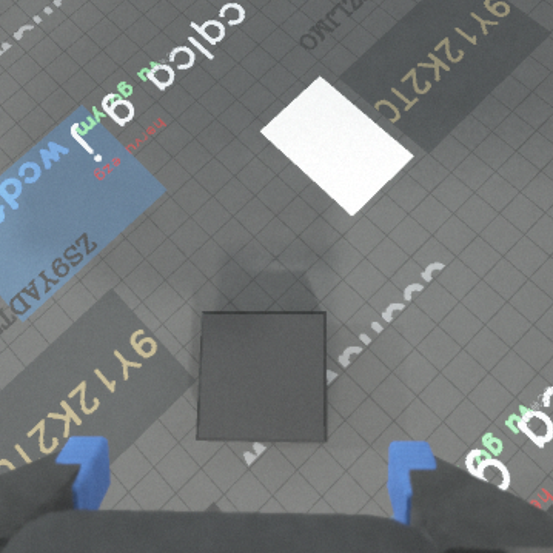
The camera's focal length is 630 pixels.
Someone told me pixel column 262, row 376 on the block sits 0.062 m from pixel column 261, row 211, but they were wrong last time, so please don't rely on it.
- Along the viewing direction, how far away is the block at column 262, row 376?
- 0.234 m
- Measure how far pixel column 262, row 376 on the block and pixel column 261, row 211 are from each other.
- 0.081 m
